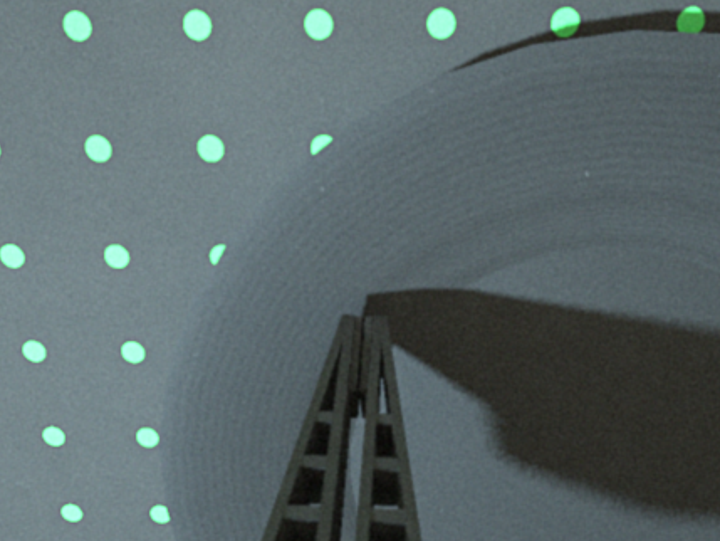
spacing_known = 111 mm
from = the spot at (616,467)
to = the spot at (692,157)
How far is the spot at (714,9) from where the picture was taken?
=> 147 mm.
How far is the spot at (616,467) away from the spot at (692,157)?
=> 111 mm.
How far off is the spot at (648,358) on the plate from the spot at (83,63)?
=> 198 mm.
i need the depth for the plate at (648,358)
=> 178 mm.
